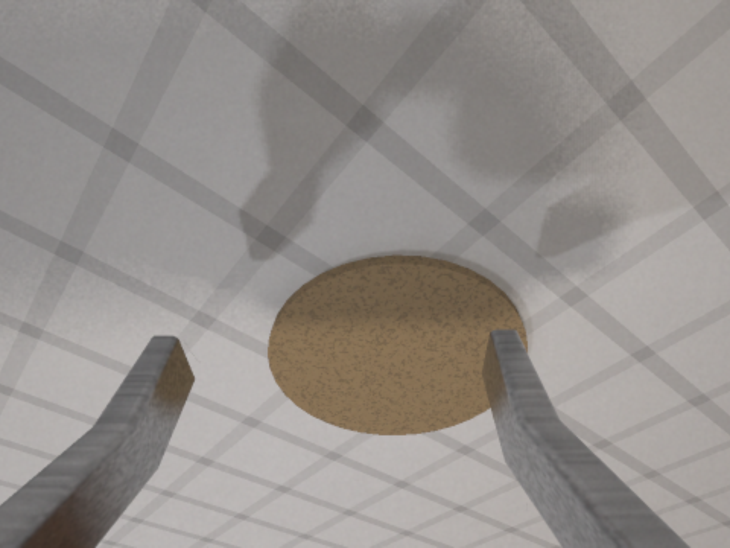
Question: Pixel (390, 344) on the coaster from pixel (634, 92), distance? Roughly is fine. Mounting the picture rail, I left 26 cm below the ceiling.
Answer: 9 cm

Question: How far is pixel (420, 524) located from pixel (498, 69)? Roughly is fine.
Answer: 23 cm

